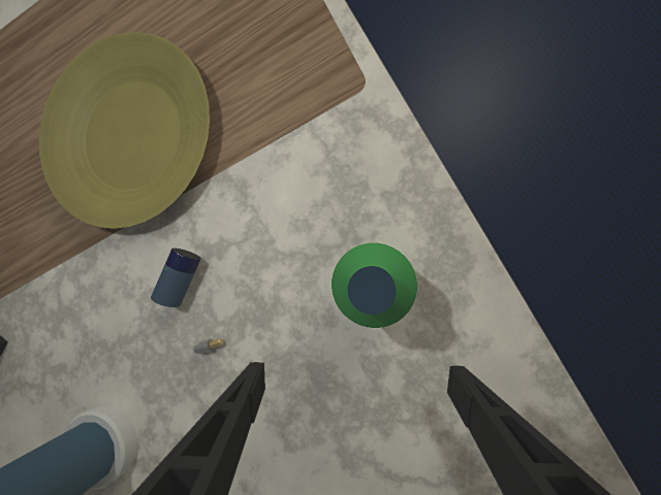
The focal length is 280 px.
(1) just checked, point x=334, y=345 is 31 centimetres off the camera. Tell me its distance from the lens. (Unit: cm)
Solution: 31 centimetres.
